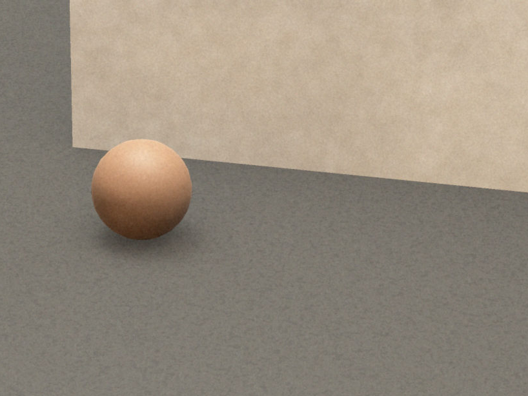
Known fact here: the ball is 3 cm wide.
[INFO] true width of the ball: 3 cm
